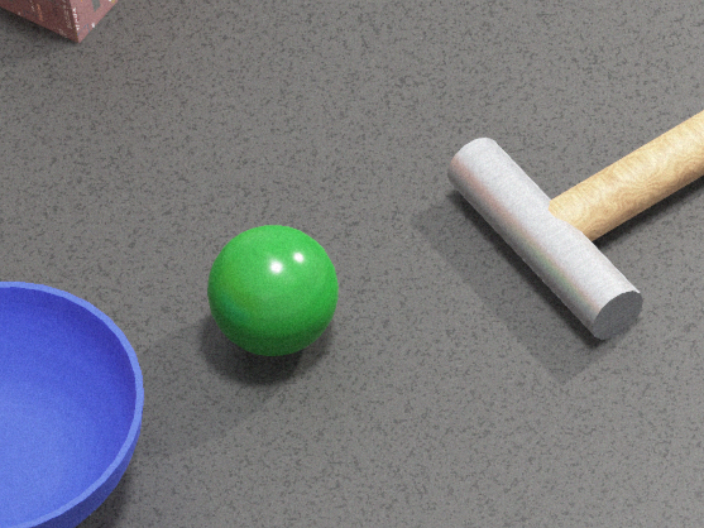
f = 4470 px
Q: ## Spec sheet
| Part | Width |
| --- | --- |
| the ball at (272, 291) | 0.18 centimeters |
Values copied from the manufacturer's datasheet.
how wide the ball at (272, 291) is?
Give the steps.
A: 0.18 centimeters can't be right, so I'll go by the picture.
Depth ~ 191.9 cm
Opposite edges: (218, 254), (327, 326)
Span in the image = sqrt((327 - 218)**2 + (326 - 254)**2) = 131 px
True span = depth * span in the image / focal length = 191.9 * 131 / 4470 = 5.6 cm
